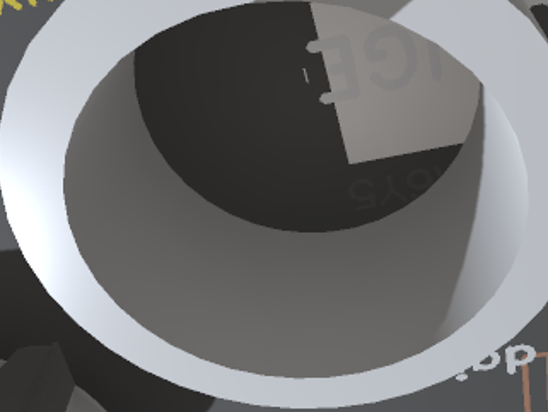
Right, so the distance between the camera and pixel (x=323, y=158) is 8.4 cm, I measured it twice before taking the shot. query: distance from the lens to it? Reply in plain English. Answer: It's 8.4 cm.
